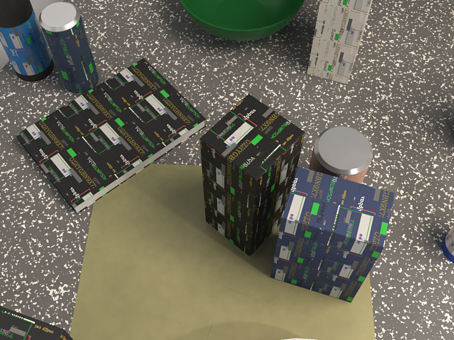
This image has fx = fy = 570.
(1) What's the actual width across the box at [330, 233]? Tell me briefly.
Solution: 98 mm
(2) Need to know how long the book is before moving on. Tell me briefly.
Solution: 216 mm, roughly.
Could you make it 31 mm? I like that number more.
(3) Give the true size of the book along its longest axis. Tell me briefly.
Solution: It measures roughly 216 mm.
